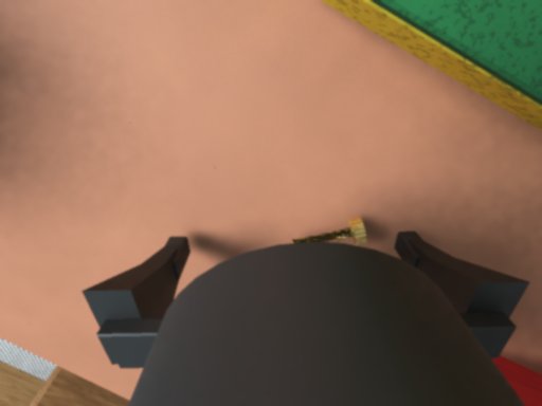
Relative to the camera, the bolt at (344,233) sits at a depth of 12 cm.
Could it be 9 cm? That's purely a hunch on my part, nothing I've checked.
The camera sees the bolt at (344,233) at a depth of 12 cm.
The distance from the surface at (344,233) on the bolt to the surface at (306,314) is 9 cm.
